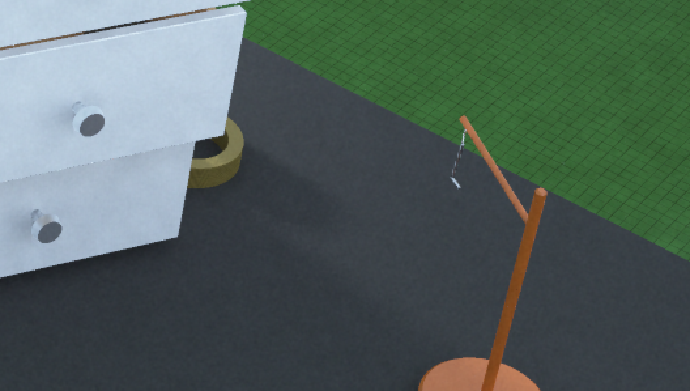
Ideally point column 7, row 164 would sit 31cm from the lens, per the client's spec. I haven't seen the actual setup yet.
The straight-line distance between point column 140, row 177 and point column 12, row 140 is 20cm.
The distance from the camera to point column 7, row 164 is 257cm.
